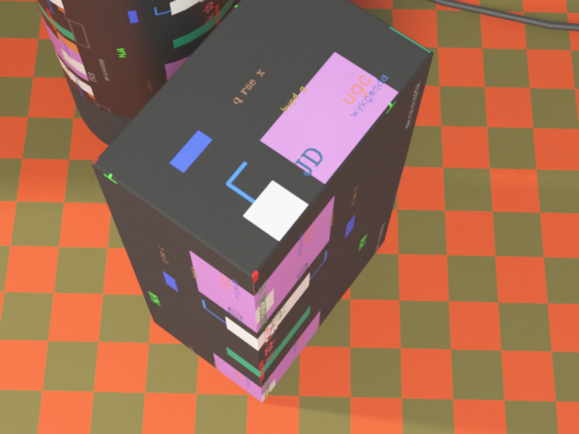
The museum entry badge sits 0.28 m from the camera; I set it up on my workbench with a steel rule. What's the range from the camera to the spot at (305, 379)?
Approx. 0.445 m
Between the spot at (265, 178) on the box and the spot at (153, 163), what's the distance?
Approx. 0.034 m
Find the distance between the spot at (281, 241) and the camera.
Approx. 0.293 m
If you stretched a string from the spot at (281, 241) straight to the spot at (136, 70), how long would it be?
Approx. 0.147 m
